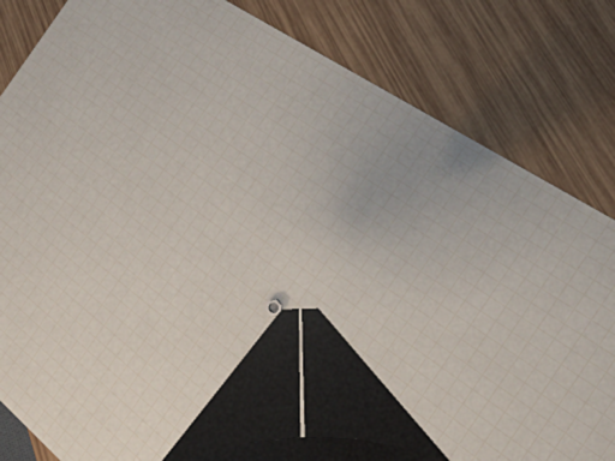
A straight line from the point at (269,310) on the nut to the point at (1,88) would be 28.8 centimetres long.
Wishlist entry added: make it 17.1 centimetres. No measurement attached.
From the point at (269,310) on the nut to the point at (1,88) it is 28.8 centimetres.
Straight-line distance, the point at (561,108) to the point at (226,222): 23.1 centimetres.
